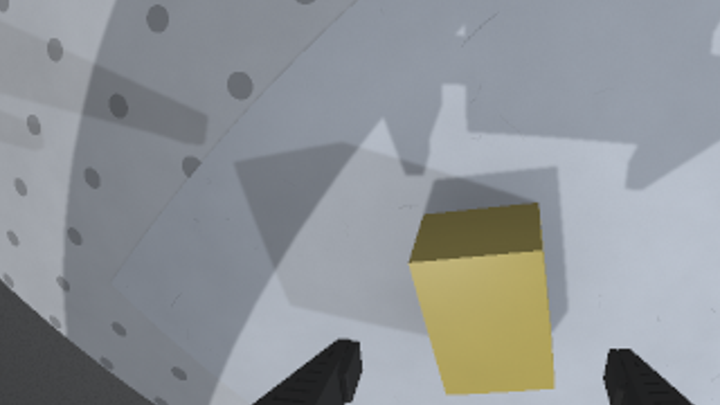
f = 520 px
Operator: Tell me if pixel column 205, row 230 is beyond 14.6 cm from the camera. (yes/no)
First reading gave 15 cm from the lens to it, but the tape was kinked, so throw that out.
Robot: Yes.
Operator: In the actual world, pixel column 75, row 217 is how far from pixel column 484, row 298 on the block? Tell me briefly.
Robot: My estimate is 19.4 cm.
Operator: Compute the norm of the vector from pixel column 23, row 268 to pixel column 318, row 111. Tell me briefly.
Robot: Around 21.5 cm.
